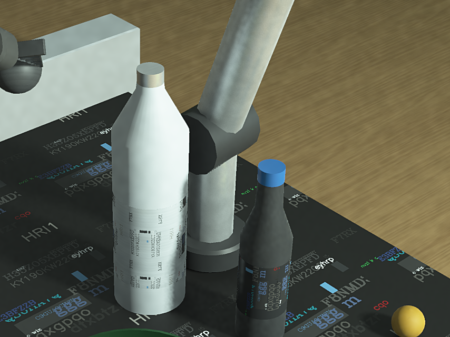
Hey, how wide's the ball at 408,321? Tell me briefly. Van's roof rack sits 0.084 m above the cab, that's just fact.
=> About 0.04 m.
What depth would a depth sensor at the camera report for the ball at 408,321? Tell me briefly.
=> It's 1.31 m away.
